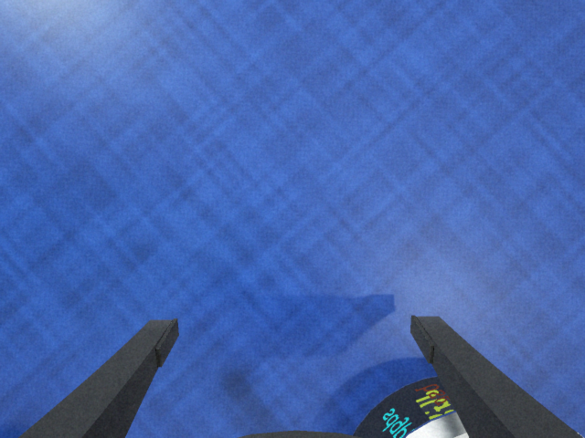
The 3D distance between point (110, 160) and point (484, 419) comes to 14.1 centimeters.
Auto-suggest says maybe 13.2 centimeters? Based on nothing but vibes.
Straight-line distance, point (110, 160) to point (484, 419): 14.1 centimeters.
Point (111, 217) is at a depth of 14.5 centimeters.
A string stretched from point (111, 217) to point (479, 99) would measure 14.5 centimeters.
